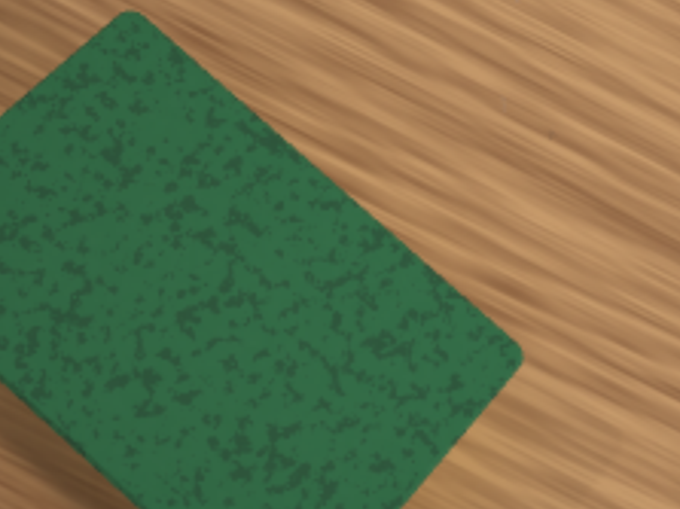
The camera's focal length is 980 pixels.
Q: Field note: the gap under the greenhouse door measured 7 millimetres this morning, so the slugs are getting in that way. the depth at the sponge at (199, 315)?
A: 169 millimetres.
